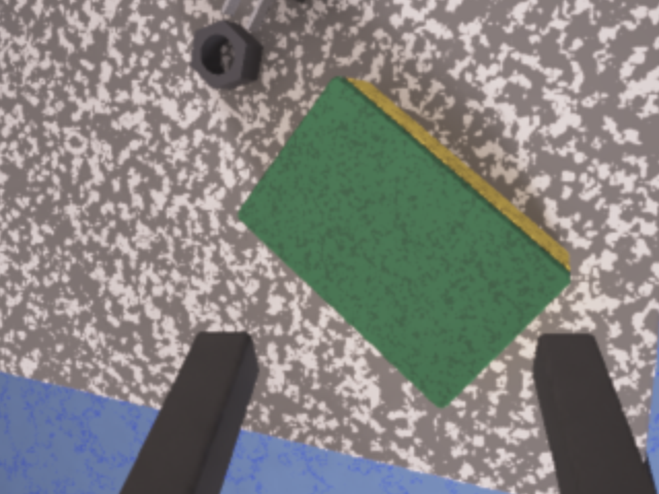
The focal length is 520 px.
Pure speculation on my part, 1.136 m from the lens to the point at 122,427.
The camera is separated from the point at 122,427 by 1.561 m.
